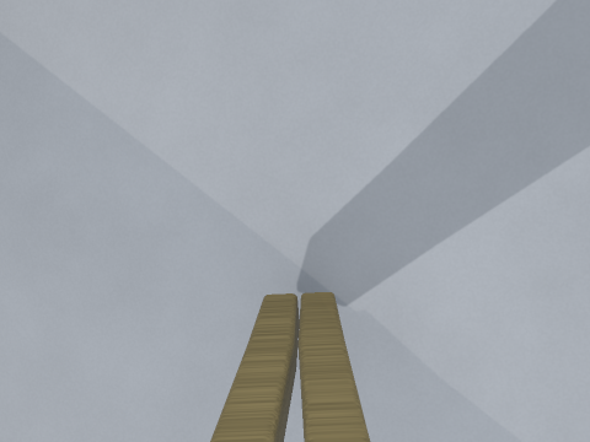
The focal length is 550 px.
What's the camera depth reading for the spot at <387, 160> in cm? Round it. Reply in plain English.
The spot at <387, 160> has a depth from the camera of 14 centimetres.

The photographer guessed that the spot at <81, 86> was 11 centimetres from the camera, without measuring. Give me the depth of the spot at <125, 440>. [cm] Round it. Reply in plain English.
Along the camera's viewing axis, the spot at <125, 440> is 16 centimetres out.

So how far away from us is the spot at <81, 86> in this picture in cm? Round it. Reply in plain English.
The spot at <81, 86> is at a depth of 16 centimetres.

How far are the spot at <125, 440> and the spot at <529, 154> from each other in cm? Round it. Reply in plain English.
Measured in 3D, the distance from the spot at <125, 440> to the spot at <529, 154> is 13 centimetres.

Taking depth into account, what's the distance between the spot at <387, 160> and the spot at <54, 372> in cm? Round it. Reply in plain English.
The 3D distance between the spot at <387, 160> and the spot at <54, 372> comes to 11 centimetres.

